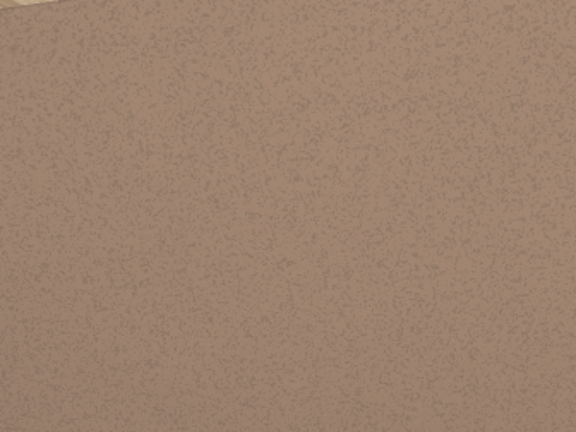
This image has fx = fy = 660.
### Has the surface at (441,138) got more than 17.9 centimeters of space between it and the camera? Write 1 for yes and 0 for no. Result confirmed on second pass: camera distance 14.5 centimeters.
0

